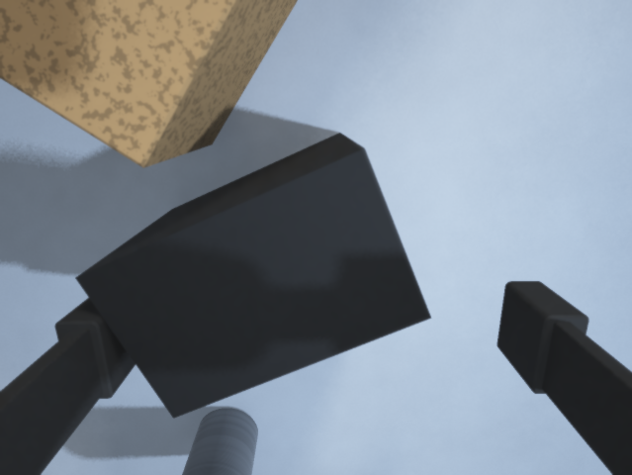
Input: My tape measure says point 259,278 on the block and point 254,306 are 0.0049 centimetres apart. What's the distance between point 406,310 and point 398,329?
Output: approx. 0.6 centimetres
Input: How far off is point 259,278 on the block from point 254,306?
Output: 0.0049 centimetres can't be right. It looks like about 0.8 centimetres.
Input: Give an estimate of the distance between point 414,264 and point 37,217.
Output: approx. 15.7 centimetres
